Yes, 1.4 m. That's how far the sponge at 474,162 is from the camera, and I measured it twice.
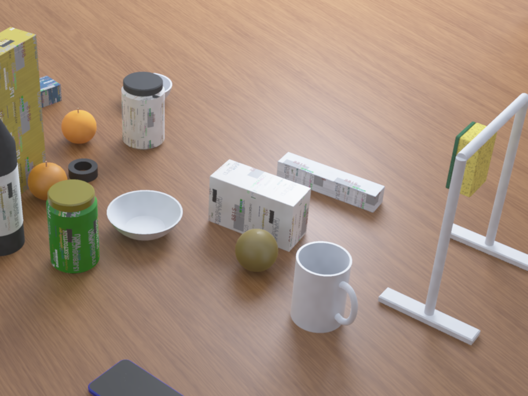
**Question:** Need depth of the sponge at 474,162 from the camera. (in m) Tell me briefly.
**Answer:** 1.4 m, as you mentioned.

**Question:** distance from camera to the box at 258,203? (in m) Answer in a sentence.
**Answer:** The camera is 1.59 m from the box at 258,203.

